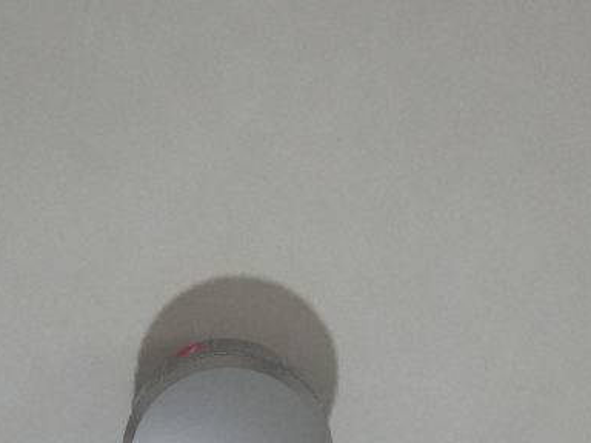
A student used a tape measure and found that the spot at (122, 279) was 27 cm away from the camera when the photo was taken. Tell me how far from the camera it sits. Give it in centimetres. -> 27
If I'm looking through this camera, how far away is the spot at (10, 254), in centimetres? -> 26.4
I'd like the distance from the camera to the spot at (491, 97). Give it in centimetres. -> 28.2
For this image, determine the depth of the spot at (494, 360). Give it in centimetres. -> 29
